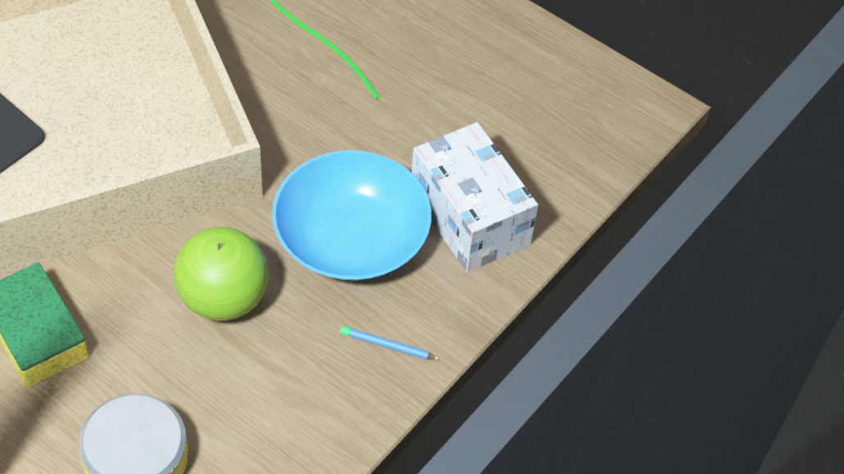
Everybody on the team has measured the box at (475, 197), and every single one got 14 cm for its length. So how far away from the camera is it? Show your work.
True size = 14.0 cm, as given
Edge pixels: (450, 133), (503, 255)
Size in pixels = sqrt((503 - 450)^2 + (255 - 133)^2) = 133 px
Focal length: about 1540 px
Distance from the camera = focal length * true size / size in pixels = 1540 * 14.0 / 133 = 162.1 cm
